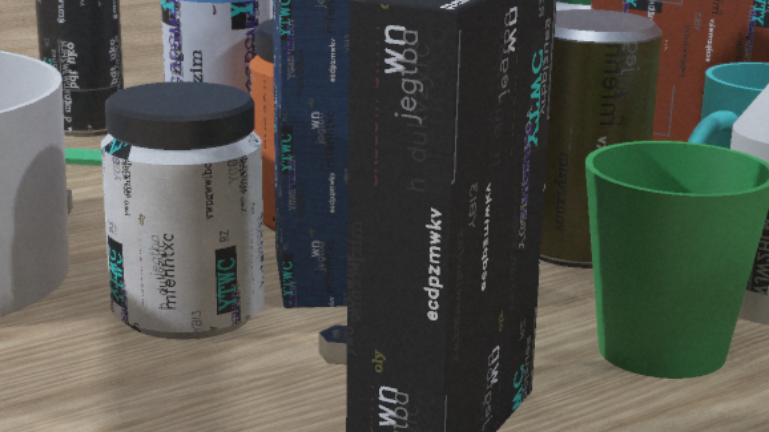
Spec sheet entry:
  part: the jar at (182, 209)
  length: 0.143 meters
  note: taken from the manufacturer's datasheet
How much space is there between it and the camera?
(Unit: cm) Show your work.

Actual size ≈ 14.3 cm (your figure)
Opposite edges: (180, 81), (184, 338)
Size in pixels = √((184 - 180)² + (338 - 81)²) = 257 px
Focal length ≈ 1430 px
Depth = focal length · actual size / size in pixels = 1430 · 14.3 / 257 = 79.6 cm
